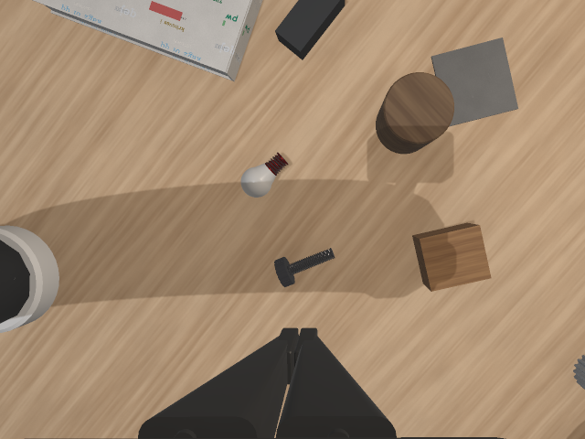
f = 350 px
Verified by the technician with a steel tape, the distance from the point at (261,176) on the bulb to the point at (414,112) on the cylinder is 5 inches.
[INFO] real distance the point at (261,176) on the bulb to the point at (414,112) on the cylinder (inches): 5
